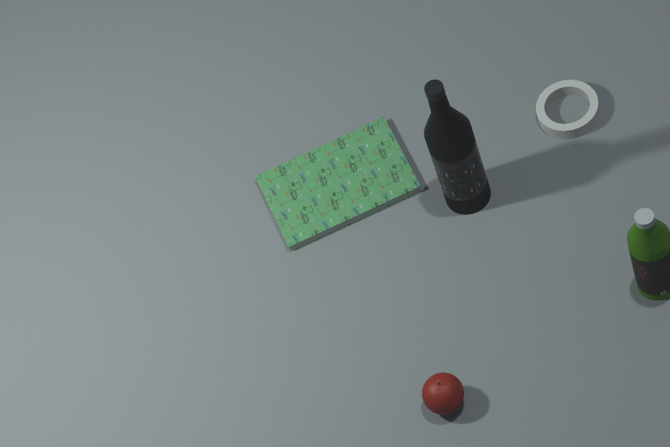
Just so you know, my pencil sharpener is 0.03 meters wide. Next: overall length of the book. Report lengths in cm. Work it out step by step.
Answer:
Depth ≈ 379.6 cm
Endpoints: (273, 213), (403, 153)
Span in the image = √((403 - 273)² + (213 - 153)²) = 143 px
Focal length ≈ 2270 px
Actual span = depth × span in the image / focal length = 379.6 × 143 / 2270 = 23.9 cm
